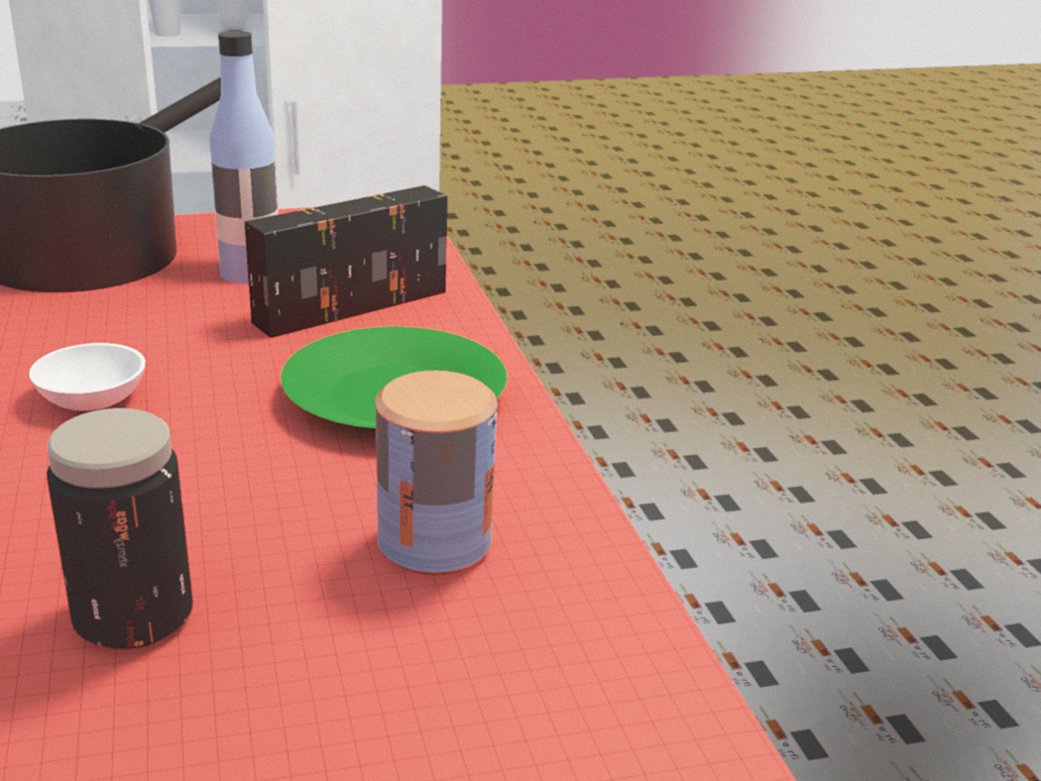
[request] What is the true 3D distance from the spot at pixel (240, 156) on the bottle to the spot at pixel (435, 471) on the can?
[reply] 51 cm.
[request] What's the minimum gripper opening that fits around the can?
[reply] 7 cm.
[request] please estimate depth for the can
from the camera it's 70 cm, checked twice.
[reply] 70 cm.
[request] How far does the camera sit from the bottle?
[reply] 109 cm.
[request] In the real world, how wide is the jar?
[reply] 7 cm.
